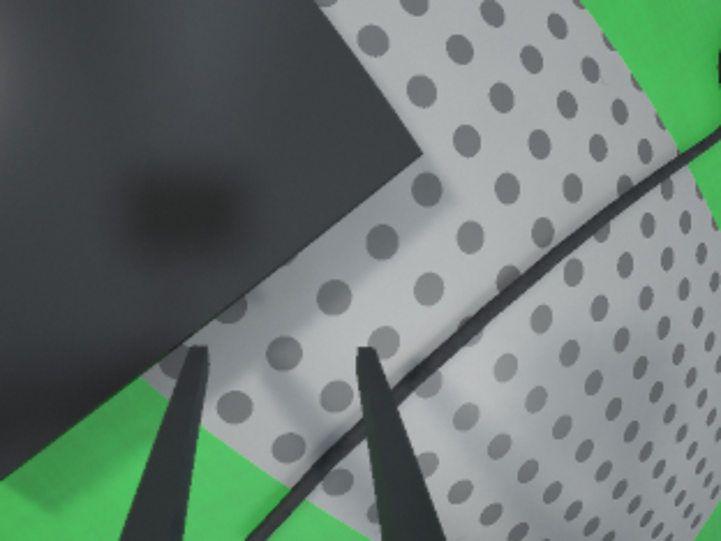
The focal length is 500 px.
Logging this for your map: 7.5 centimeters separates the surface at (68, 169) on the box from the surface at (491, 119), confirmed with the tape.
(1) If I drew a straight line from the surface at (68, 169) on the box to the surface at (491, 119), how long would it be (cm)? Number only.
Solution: 7.5
